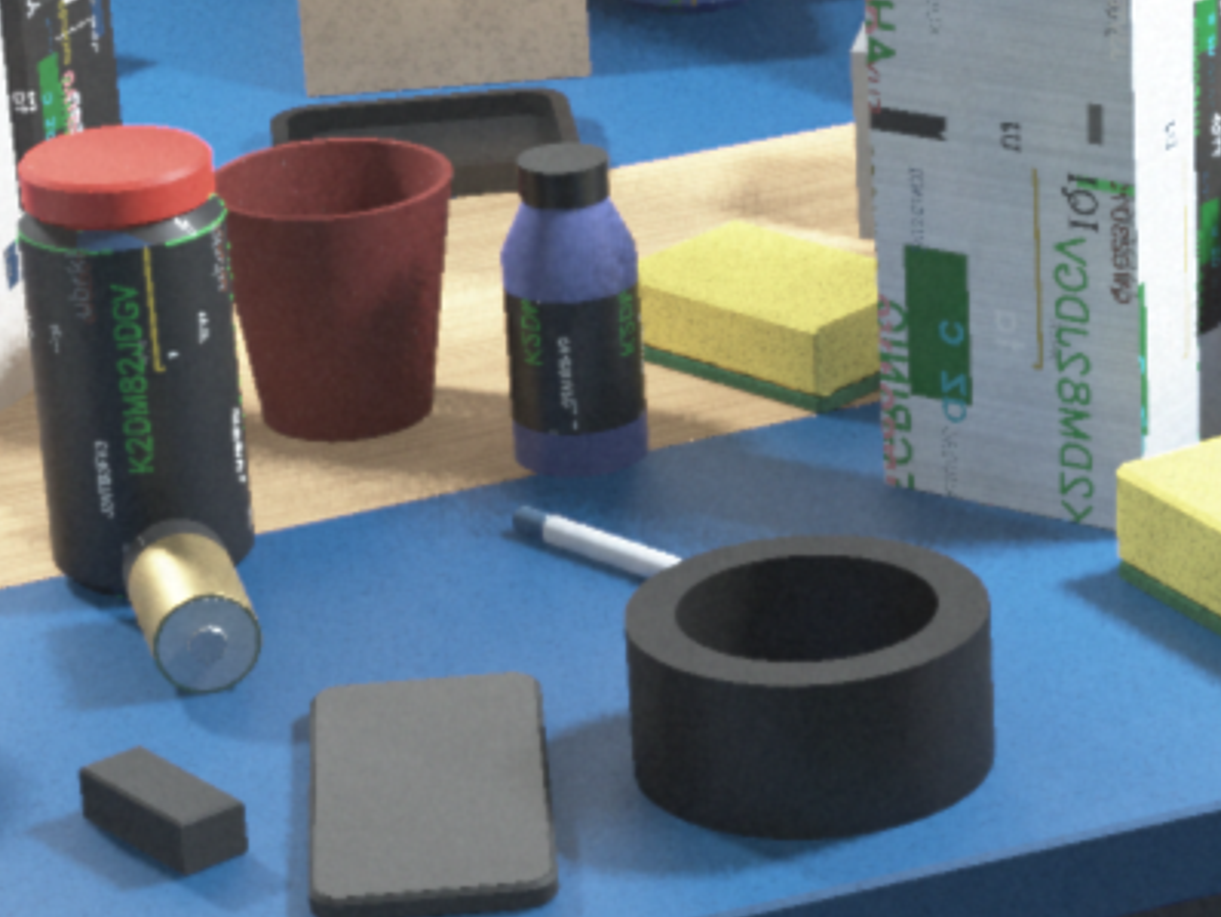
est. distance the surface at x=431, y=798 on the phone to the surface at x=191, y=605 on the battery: 0.4 feet
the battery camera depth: 5 feet
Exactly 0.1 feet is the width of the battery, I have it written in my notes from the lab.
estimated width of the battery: 0.1 feet
